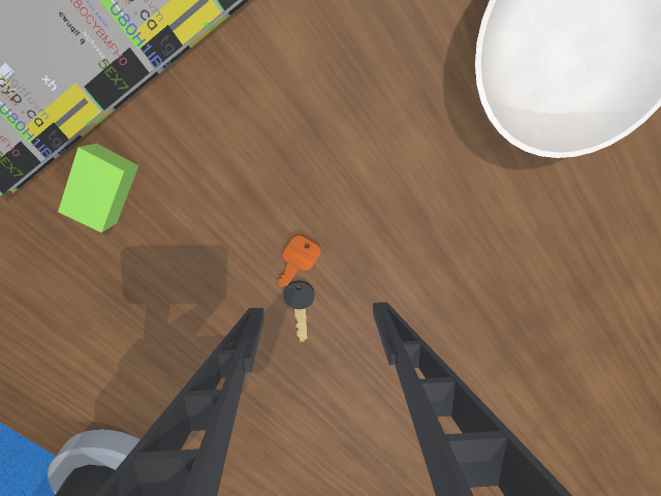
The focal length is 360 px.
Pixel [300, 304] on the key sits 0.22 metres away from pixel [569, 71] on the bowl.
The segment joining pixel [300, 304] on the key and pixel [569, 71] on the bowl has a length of 0.22 metres.
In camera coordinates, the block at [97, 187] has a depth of 0.211 metres.
